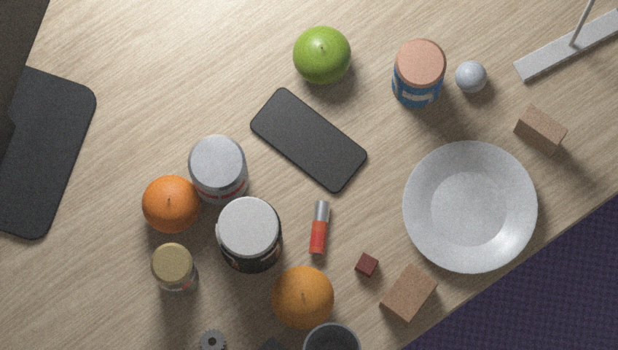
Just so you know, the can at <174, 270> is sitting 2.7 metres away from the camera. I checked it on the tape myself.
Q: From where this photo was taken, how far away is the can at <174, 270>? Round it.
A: 2.7 metres.
